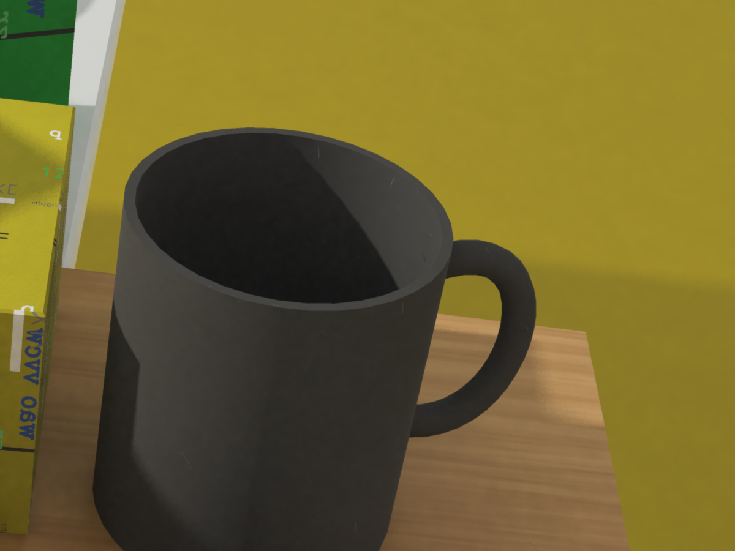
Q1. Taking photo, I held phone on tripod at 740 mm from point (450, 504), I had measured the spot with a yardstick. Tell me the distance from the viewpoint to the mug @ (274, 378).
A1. 620 mm.

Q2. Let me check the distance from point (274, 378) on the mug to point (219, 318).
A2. 28 mm.

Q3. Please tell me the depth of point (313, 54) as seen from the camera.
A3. 3337 mm.

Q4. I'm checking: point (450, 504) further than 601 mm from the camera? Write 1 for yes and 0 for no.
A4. 1

